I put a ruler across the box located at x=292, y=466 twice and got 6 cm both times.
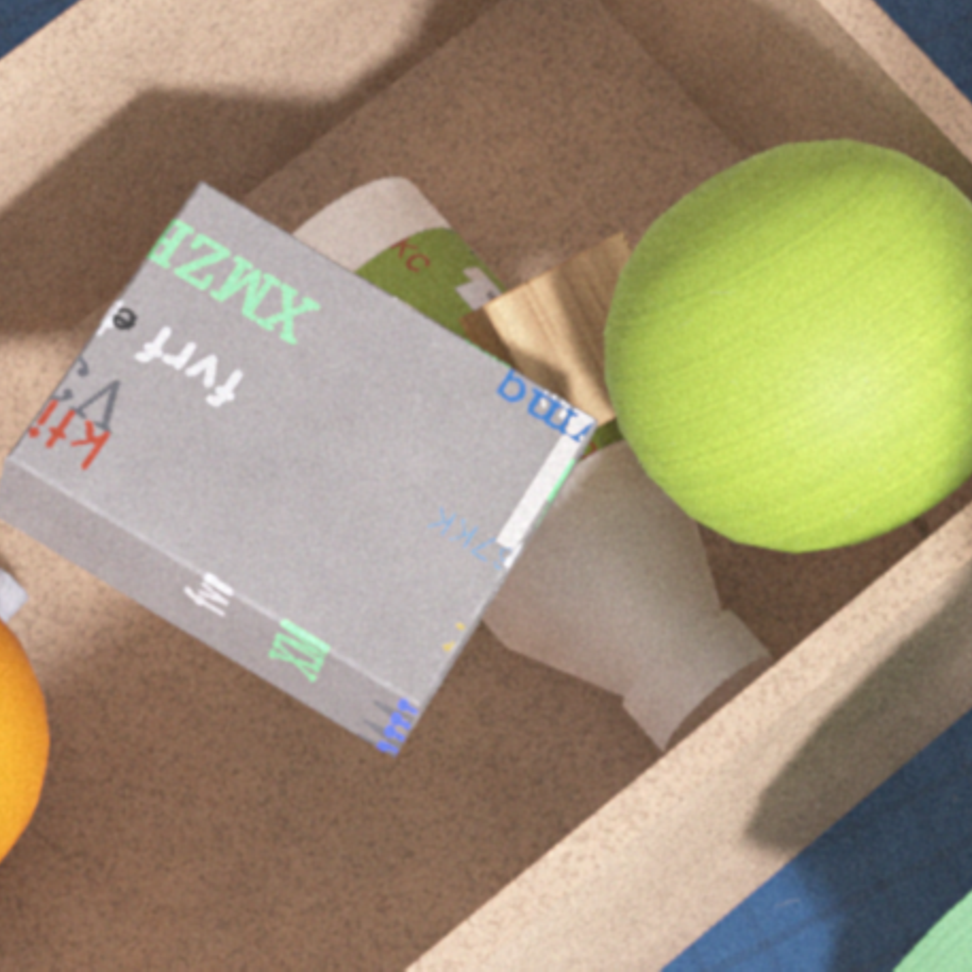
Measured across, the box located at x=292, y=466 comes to 6 cm.
